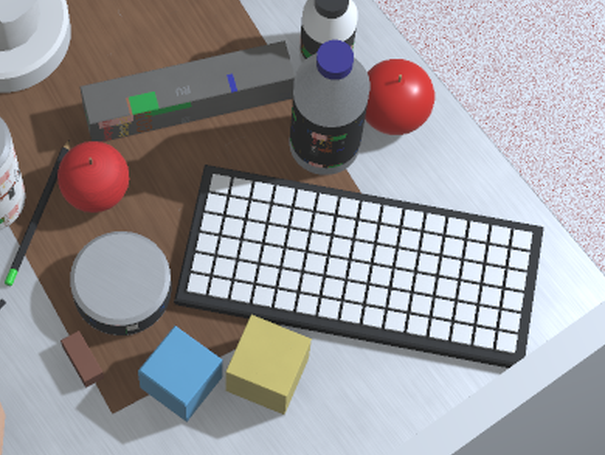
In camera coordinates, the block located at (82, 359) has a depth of 149 cm.
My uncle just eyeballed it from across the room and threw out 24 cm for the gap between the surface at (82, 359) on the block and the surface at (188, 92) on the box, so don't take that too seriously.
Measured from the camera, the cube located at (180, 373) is 146 cm away.
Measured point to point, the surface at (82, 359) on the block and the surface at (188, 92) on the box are 25 cm apart.
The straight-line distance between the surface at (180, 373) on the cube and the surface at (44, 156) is 26 cm.
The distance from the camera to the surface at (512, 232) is 156 cm.
